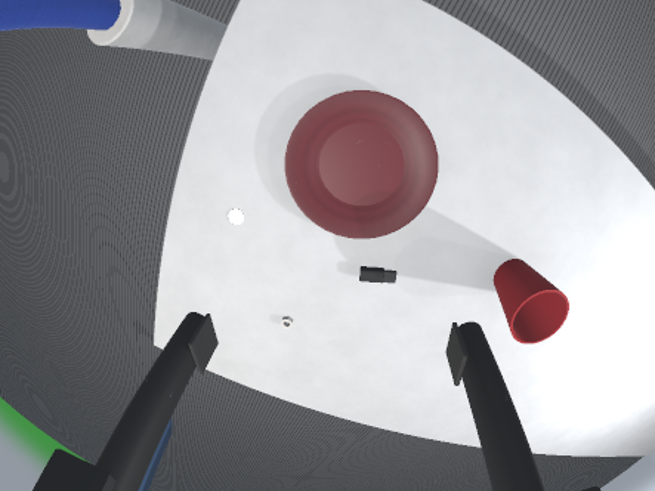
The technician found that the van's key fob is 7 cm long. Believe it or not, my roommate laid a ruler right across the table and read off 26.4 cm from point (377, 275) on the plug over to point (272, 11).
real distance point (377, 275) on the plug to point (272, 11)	26.4 cm
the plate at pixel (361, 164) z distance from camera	27.7 cm
